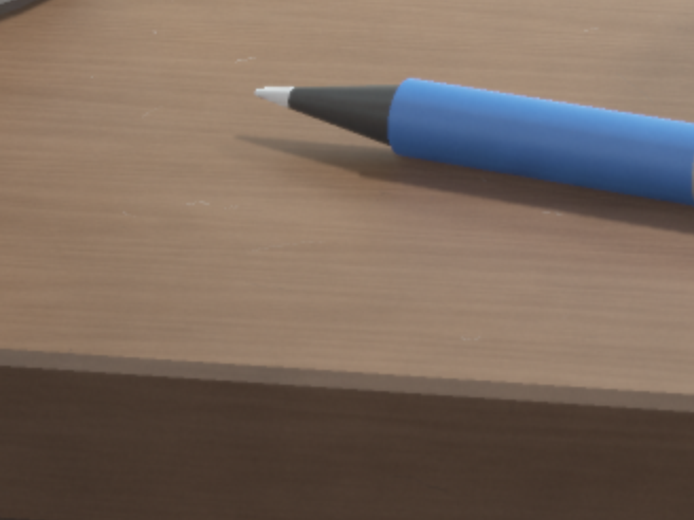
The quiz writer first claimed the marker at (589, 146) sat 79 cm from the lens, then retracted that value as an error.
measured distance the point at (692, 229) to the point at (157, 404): 11 cm
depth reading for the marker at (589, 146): 57 cm
